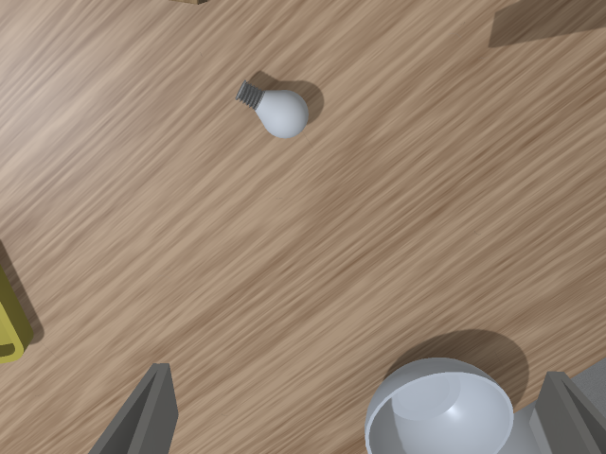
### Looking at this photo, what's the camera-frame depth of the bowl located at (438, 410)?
45.7 centimeters

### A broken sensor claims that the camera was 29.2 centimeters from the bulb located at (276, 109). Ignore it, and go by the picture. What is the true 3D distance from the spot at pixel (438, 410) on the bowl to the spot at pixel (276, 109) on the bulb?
31 centimeters

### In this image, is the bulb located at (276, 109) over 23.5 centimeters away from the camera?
Yes

